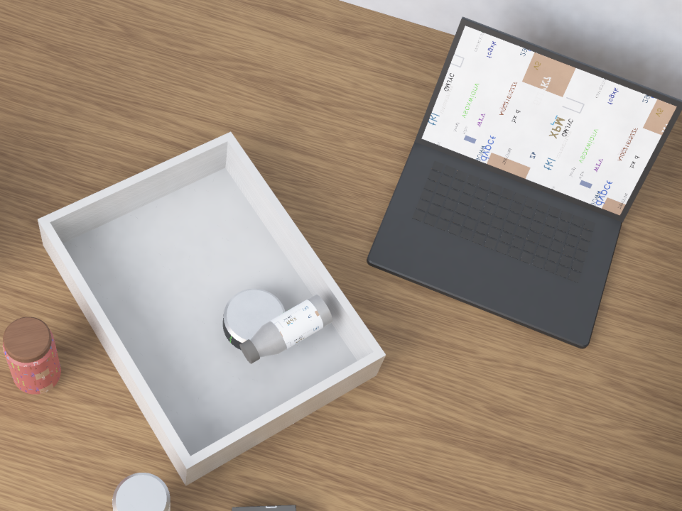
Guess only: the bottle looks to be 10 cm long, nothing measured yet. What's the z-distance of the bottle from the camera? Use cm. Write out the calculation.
Actual size ≈ 12.7 cm
Edges: (244, 354), (327, 306)
Size in the image = √((327 - 244)² + (354 - 306)²) = 96 px
Focal length ≈ 1080 px
Distance from the camera = focal length · actual size / size in the image = 1080 · 12.7 / 96 = 142.9 cm
